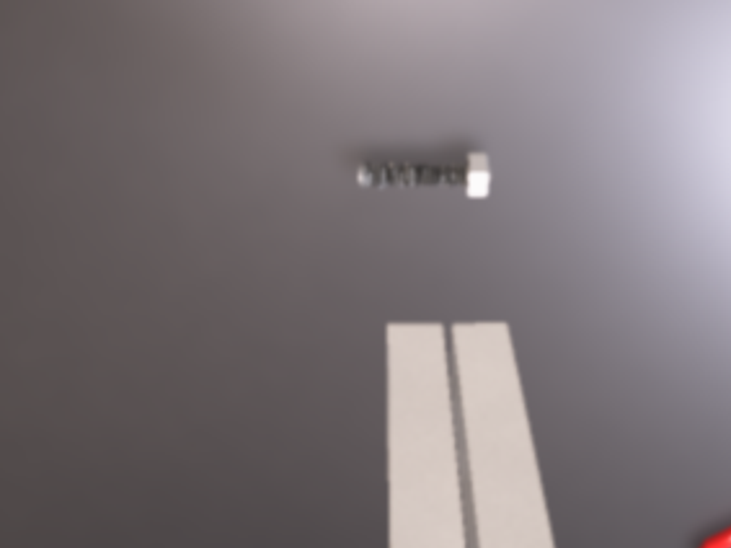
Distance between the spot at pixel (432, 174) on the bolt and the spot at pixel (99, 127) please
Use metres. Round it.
About 0.08 m.
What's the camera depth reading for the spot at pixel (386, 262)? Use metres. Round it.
About 0.2 m.
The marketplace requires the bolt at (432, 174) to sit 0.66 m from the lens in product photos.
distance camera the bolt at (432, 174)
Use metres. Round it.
About 0.18 m.
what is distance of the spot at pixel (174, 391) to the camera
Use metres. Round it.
About 0.23 m.
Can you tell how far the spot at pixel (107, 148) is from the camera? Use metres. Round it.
About 0.19 m.
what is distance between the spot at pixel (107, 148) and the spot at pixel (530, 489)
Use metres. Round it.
About 0.14 m.
